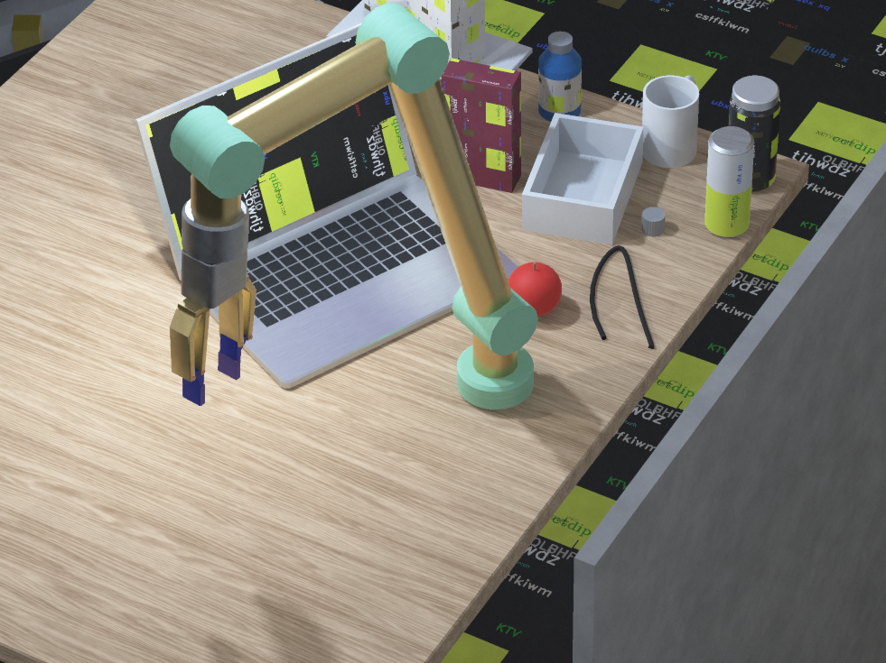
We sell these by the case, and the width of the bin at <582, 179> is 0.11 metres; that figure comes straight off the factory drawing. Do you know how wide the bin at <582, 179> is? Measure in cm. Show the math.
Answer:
Real size ≈ 11.0 cm (from the question)
No estimate is needed, so the answer is 11.0 cm.
